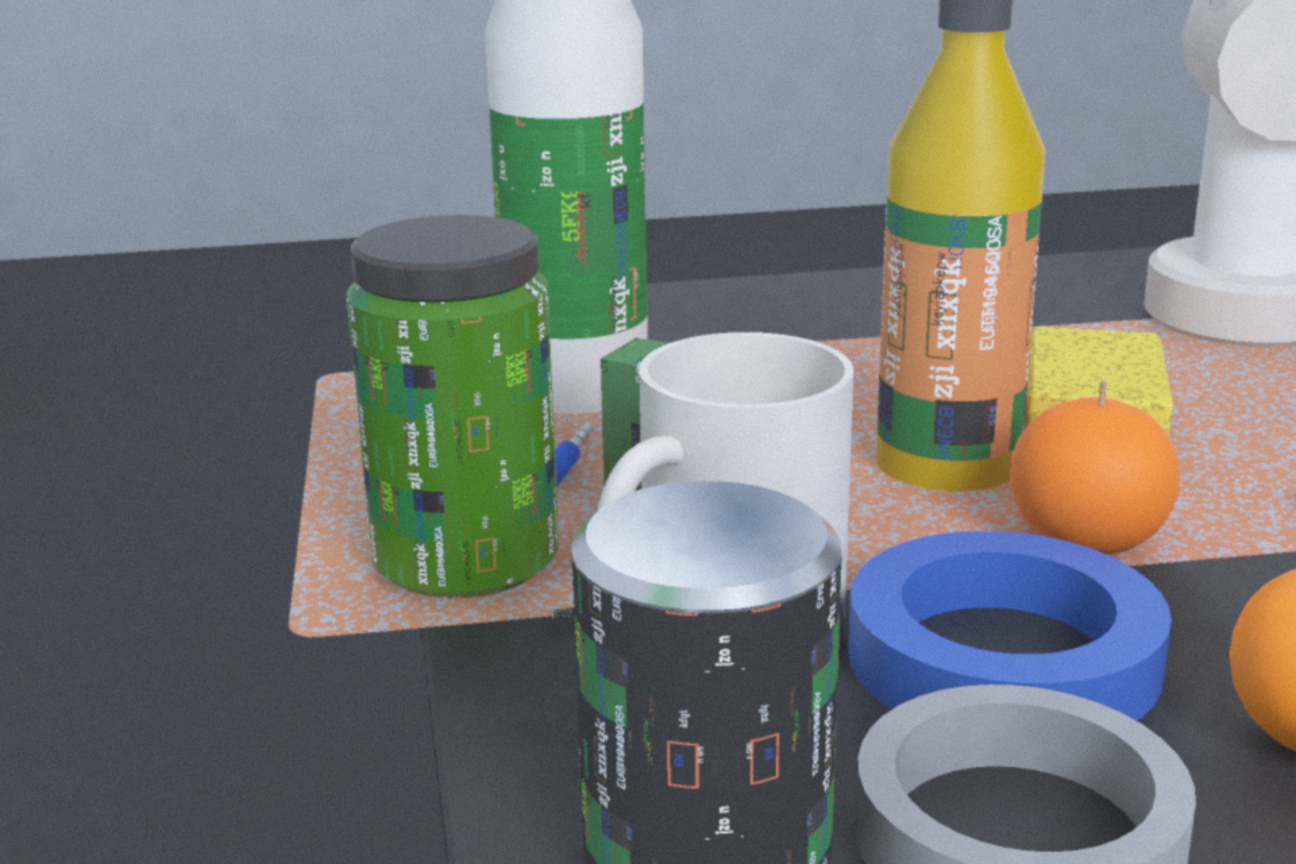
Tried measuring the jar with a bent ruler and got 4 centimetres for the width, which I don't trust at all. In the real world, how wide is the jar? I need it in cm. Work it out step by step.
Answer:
Depth ≈ 61.7 cm
Opposite edges: (358, 413), (552, 400)
Size in pixels = √((552 − 358)² + (413 − 400)²) = 194 px
Focal length ≈ 1600 px
Physical size = depth × size in pixels / focal length = 61.7 × 194 / 1600 = 7.5 cm
